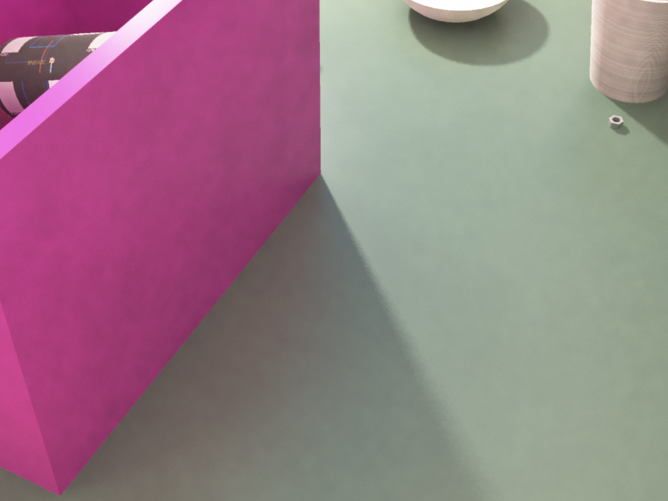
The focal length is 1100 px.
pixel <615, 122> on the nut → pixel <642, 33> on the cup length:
68 millimeters
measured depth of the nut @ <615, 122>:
820 millimeters
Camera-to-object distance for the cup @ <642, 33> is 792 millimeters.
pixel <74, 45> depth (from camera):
662 millimeters
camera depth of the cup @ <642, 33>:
792 millimeters
